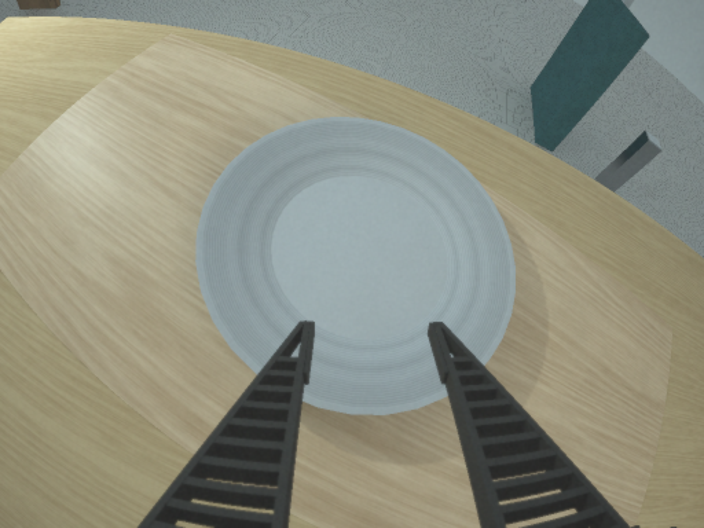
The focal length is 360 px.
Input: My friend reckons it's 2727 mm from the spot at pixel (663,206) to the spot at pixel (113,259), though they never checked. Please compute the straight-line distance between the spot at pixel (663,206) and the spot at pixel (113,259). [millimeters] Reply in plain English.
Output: The spot at pixel (663,206) and the spot at pixel (113,259) are 2269 mm apart.
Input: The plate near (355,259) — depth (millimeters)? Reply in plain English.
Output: Measured from the camera, the plate near (355,259) is 219 mm away.
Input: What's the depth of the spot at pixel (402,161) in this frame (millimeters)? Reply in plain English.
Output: Measured from the camera, the spot at pixel (402,161) is 249 mm away.
